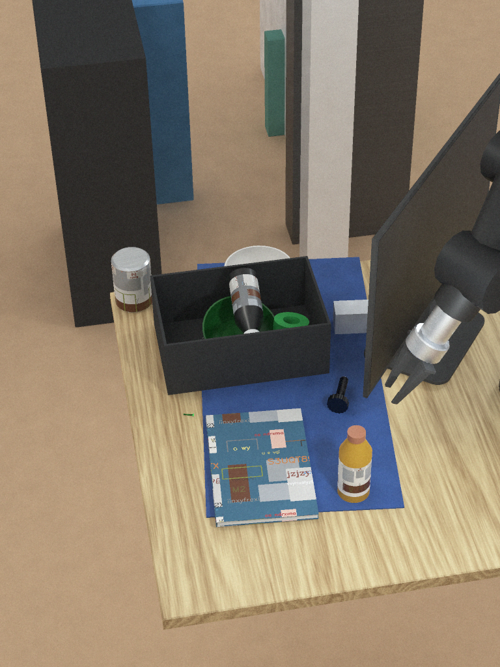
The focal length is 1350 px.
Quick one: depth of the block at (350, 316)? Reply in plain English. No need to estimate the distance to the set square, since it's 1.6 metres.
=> The distance from the camera to the block at (350, 316) is 2.54 metres.
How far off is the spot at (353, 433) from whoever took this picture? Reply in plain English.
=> The distance from the camera to the spot at (353, 433) is 2.18 metres.
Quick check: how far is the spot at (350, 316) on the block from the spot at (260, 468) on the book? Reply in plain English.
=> The vector from the spot at (350, 316) on the block to the spot at (260, 468) on the book has a length of 0.4 metres.
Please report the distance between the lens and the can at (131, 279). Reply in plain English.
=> The can at (131, 279) has a depth from the camera of 2.57 metres.
